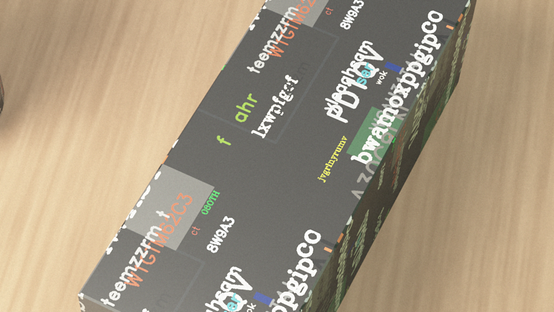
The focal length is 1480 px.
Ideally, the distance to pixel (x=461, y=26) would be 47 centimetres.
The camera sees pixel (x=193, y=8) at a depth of 68 centimetres.
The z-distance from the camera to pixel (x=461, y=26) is 60 centimetres.
